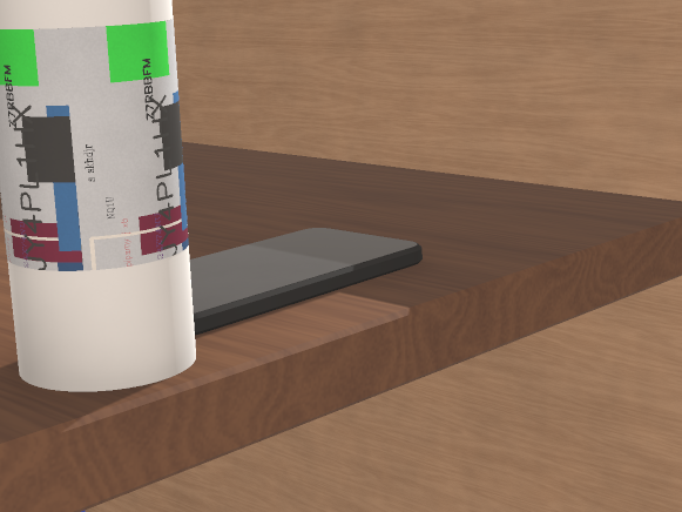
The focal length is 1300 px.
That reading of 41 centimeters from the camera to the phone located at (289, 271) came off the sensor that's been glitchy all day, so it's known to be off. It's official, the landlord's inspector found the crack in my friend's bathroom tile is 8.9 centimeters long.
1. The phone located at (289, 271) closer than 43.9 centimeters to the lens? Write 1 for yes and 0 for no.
0
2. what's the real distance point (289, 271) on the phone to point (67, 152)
The distance is about 14.8 centimeters.
